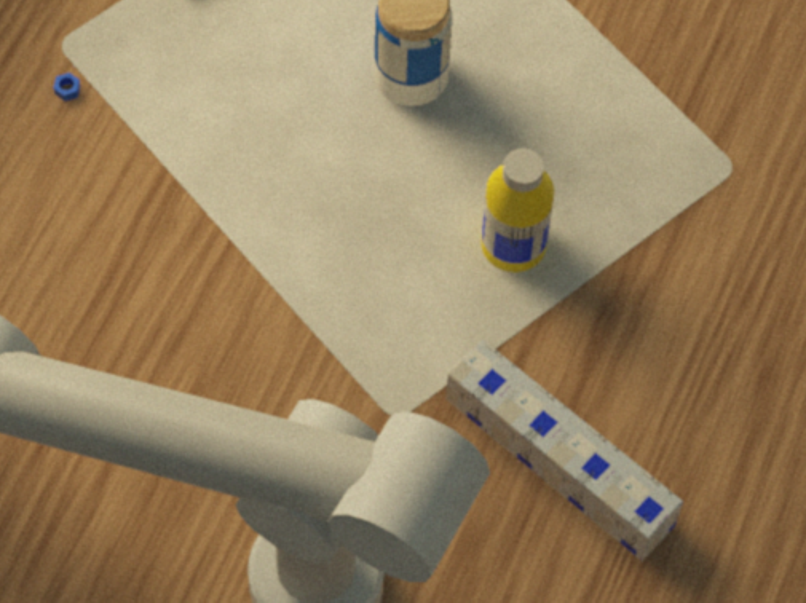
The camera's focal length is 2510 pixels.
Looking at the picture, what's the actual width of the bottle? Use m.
About 0.05m.
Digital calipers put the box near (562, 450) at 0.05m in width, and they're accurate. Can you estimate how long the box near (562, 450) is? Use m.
0.19m end to end.
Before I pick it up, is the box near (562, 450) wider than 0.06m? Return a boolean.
false
